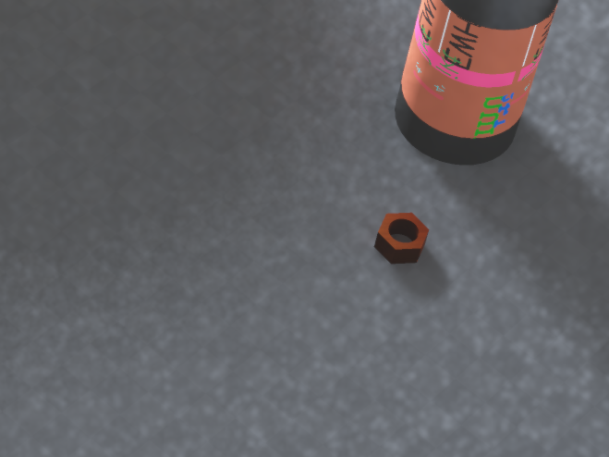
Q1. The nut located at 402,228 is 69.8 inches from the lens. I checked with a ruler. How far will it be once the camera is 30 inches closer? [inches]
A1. It works out to 39.8 inches.

